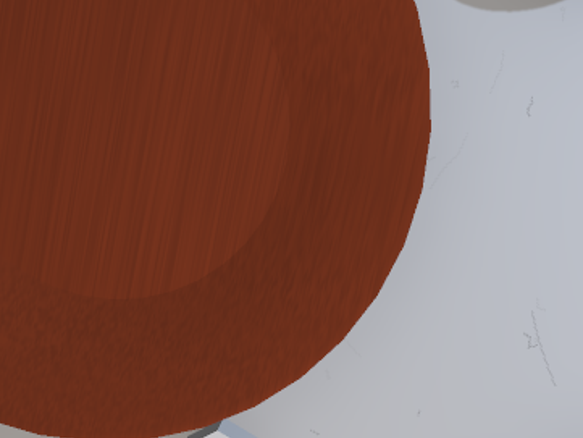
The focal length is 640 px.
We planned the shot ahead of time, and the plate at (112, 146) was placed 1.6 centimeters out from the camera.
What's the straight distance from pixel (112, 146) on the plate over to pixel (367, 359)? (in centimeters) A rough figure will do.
Approximately 11 centimeters
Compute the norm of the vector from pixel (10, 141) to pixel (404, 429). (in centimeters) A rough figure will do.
Approximately 17 centimeters
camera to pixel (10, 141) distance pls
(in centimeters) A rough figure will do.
Approximately 22 centimeters
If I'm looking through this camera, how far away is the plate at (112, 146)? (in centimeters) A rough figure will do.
I think there's been a mix-up: it looks like 22 centimeters, not 1.6 centimeters.
